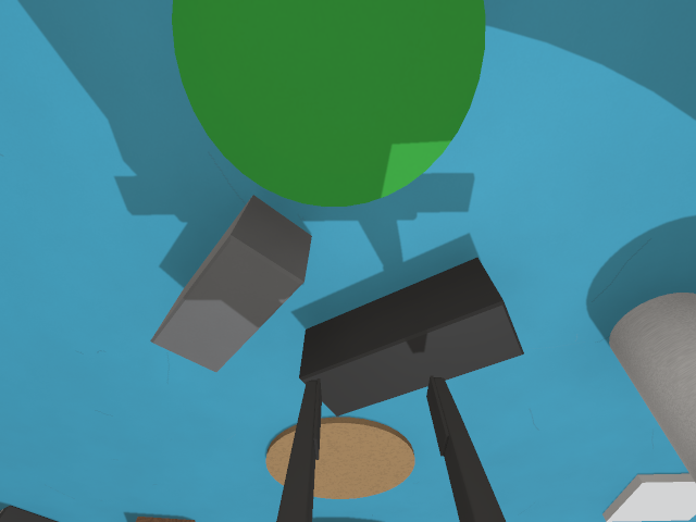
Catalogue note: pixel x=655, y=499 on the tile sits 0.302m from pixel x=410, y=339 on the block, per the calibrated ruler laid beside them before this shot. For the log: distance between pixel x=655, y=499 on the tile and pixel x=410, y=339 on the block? 0.302m.
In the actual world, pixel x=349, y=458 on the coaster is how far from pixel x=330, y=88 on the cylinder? 0.241m.
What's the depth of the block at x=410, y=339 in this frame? 0.135m.
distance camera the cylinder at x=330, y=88 0.064m.
